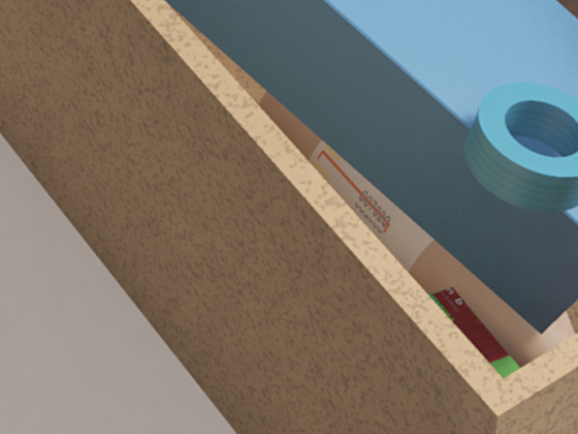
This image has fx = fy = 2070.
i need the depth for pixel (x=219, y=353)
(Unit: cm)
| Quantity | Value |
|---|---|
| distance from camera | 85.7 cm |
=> 85.7
